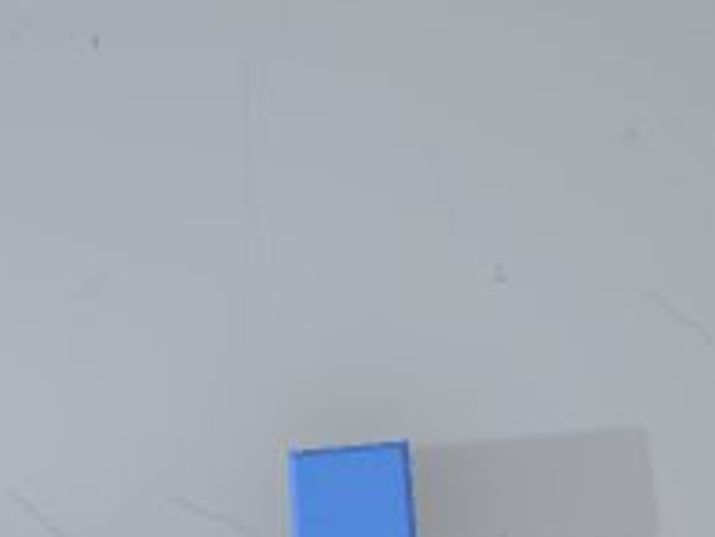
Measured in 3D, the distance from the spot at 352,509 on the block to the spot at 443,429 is 1.3 in.
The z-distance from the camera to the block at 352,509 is 7 in.
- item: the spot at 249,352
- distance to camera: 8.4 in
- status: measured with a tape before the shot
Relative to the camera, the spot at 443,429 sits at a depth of 8.1 in.
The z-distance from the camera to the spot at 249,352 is 8.4 in.
